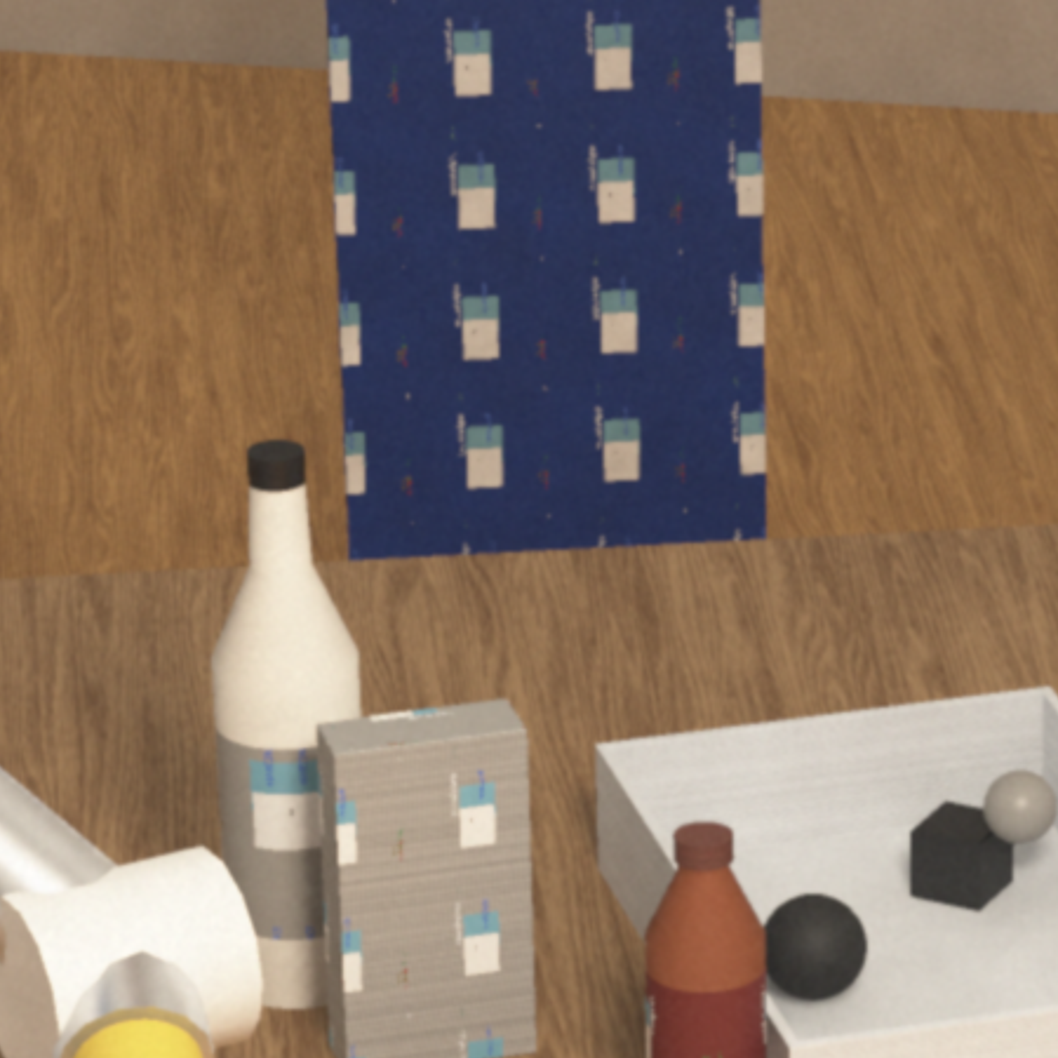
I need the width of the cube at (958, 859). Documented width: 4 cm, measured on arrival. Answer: 4 cm
